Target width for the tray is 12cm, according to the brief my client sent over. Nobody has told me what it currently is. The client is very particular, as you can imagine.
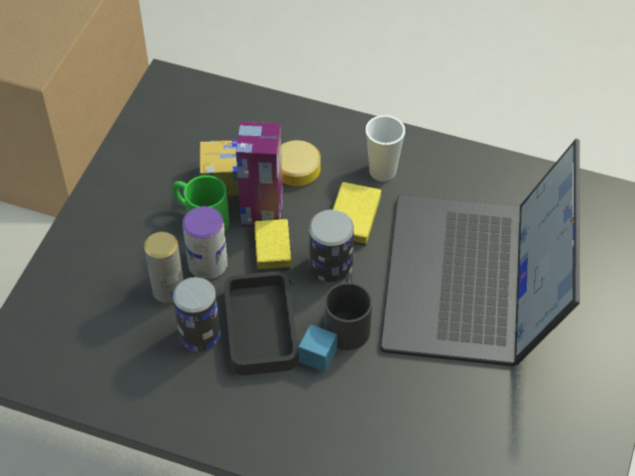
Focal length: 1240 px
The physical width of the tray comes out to 11cm.
